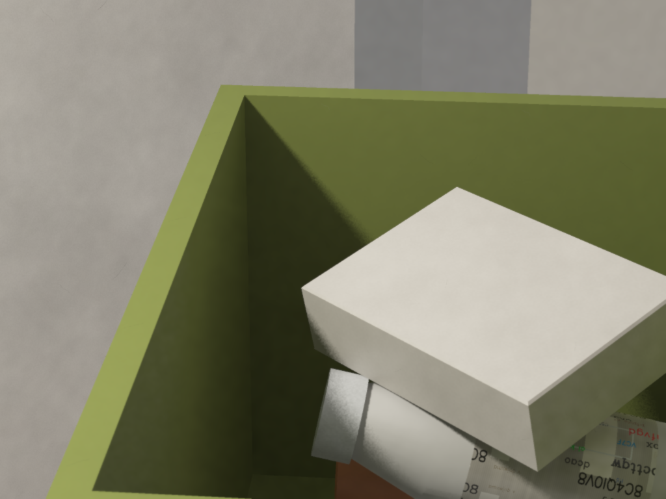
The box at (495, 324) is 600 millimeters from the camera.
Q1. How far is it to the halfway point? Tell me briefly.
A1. It works out to 300 millimeters.

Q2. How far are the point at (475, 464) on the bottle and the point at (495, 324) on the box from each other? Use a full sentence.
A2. In the real scene, the point at (475, 464) on the bottle and the point at (495, 324) on the box are separated by 48 millimeters, point to point.

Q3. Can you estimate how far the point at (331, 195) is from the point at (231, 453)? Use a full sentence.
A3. Going straight from the point at (231, 453) to the point at (331, 195) covers 105 millimeters.

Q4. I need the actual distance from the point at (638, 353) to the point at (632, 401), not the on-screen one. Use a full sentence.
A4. A string stretched from the point at (638, 353) to the point at (632, 401) would measure 164 millimeters.

